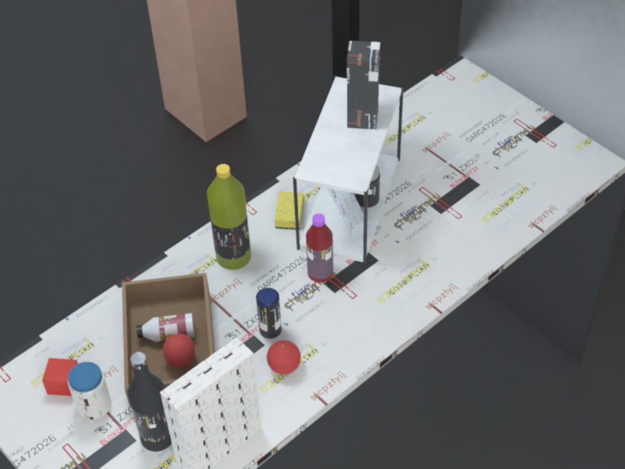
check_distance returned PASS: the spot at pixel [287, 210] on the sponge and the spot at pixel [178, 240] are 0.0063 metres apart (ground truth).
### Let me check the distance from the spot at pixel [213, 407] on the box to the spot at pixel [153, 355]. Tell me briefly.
Straight line: 0.38 metres.

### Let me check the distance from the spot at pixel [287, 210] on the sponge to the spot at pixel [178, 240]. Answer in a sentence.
It looks closer to 1.27 metres, so I'd double-check that 0.0063 metres.

